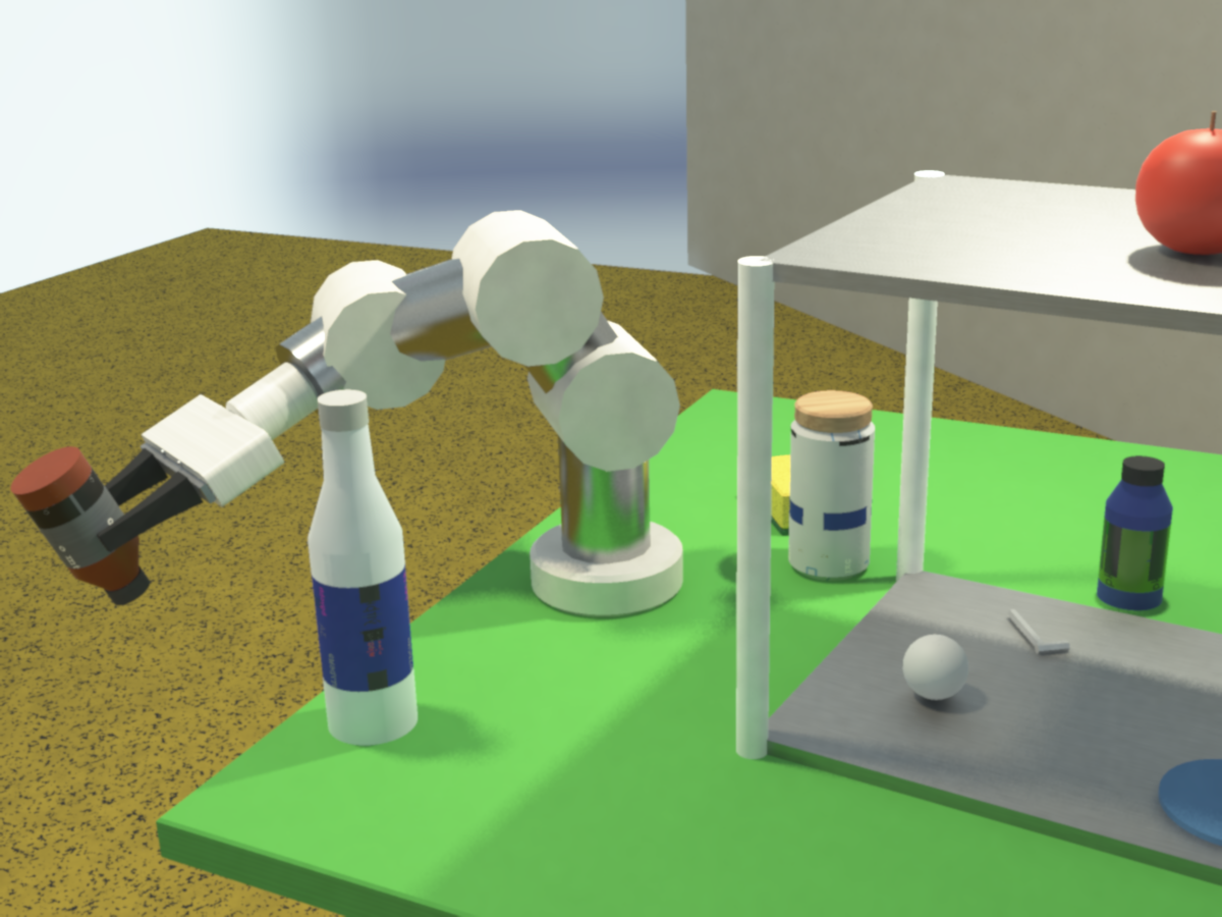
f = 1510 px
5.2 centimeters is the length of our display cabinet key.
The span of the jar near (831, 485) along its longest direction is 14.9 centimeters.
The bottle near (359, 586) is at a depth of 95.1 centimeters.
